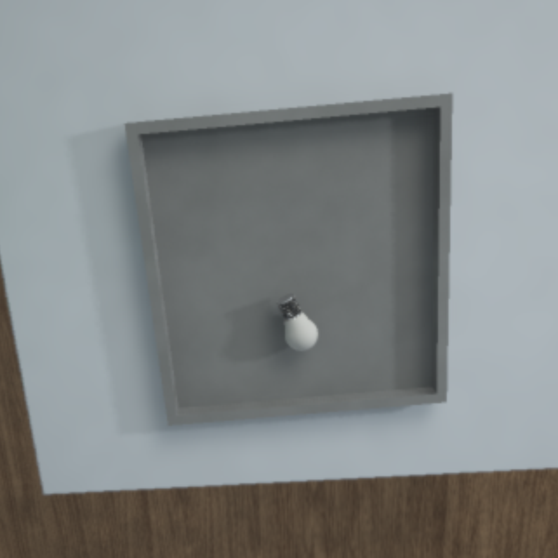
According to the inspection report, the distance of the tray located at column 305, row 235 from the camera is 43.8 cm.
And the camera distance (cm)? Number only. 43.8
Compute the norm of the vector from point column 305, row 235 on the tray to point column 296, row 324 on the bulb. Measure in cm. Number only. 6.2
